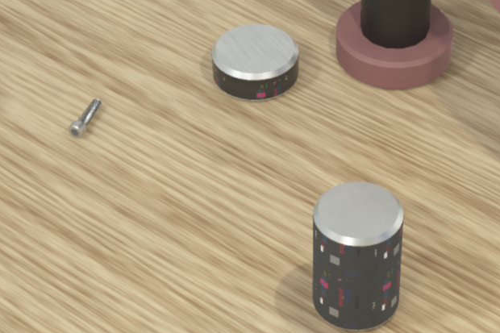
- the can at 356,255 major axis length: 0.13 m
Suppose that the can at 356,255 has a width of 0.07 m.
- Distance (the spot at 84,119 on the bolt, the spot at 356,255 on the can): 0.36 m
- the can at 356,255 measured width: 0.07 m
